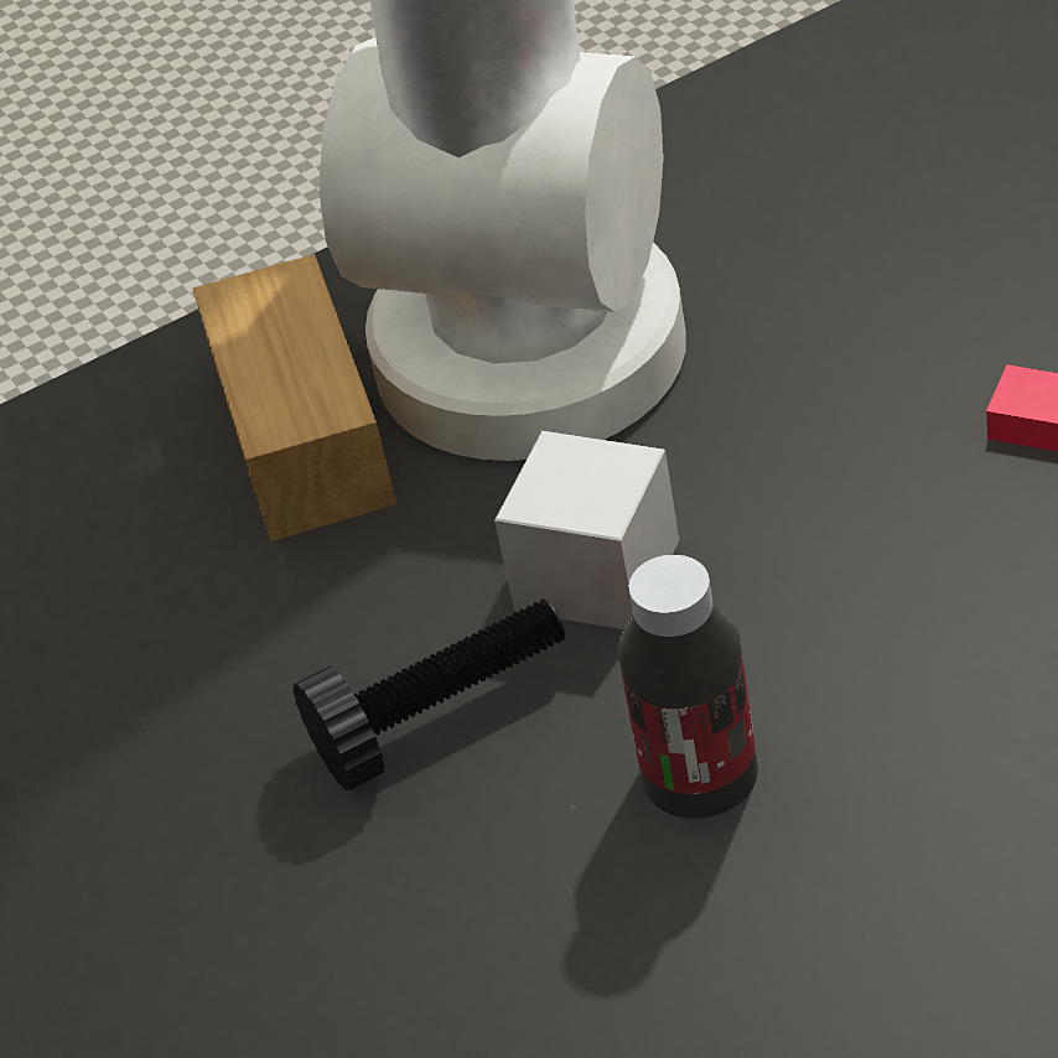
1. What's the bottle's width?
around 4.5cm
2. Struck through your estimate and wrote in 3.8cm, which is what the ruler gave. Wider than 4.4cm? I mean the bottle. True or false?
false
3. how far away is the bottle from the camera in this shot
around 89.9cm
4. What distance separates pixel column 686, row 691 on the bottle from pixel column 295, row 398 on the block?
around 23cm
